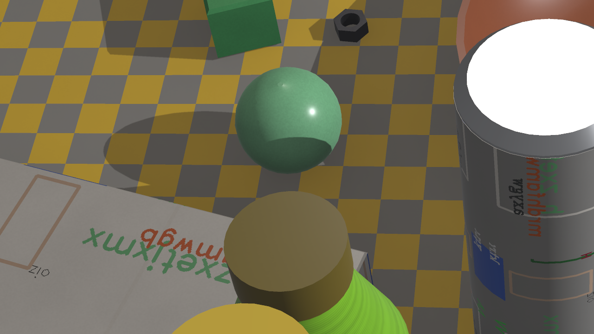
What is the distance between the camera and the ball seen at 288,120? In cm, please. 55.3 cm, roughly.
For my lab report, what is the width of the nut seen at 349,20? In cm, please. Something like 1.4 cm.
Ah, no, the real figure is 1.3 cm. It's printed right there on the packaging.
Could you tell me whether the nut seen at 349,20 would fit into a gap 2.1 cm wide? yep
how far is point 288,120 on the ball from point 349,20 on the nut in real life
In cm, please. Straight line: 8.8 cm.
